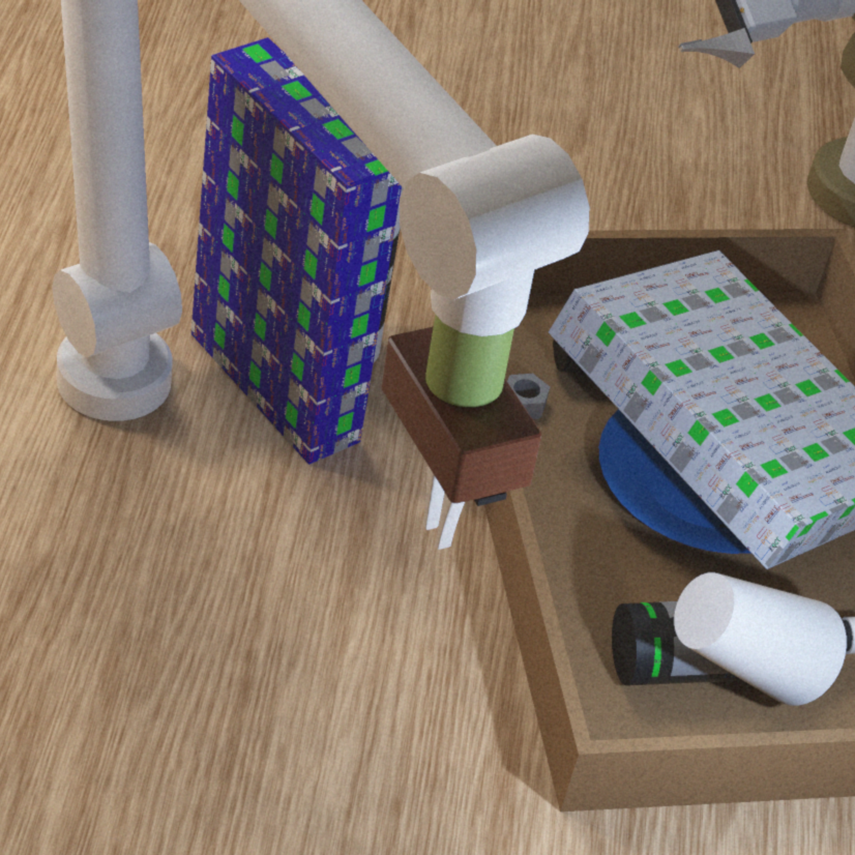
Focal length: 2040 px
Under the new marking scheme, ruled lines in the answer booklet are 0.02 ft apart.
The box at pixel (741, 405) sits 6 ft from the camera.
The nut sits 6 ft from the camera.
